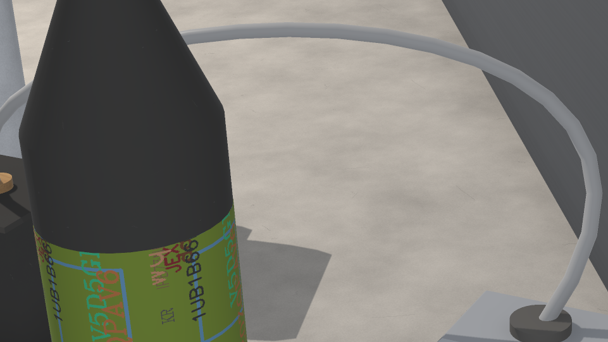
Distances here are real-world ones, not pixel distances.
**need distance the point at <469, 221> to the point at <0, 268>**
roughly 28.9 cm

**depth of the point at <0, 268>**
It's 72.2 cm away.

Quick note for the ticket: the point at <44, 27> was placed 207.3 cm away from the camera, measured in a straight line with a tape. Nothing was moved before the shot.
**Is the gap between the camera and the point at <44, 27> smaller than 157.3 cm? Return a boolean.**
false

